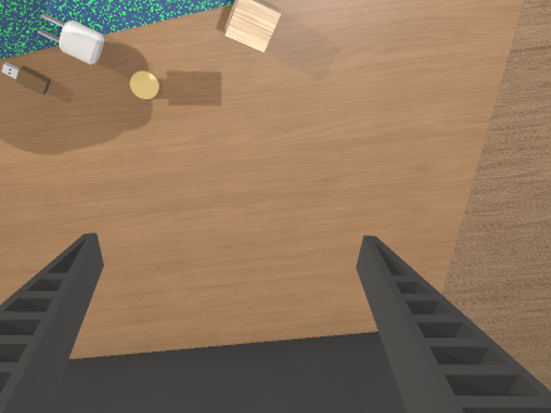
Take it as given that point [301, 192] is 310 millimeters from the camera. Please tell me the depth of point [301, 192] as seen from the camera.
310 millimeters

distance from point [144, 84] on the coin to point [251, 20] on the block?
81 millimeters

